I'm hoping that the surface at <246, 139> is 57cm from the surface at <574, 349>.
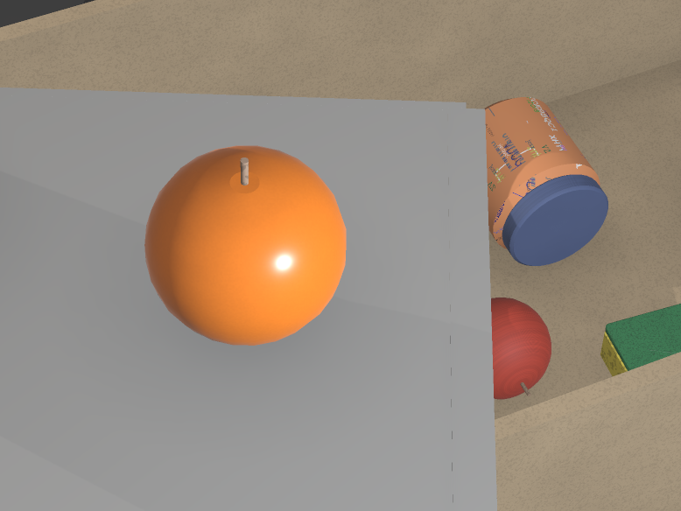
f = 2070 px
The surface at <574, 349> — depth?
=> 140cm
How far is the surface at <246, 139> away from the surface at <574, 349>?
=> 69cm
